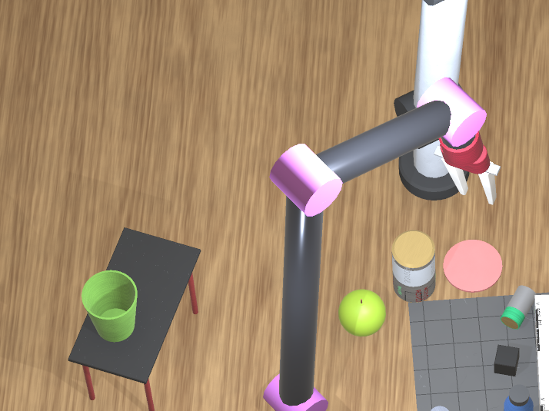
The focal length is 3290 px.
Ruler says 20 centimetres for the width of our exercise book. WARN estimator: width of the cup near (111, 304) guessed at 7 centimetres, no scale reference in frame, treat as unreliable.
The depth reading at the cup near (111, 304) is 492 centimetres.
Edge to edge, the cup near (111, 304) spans 8 centimetres.
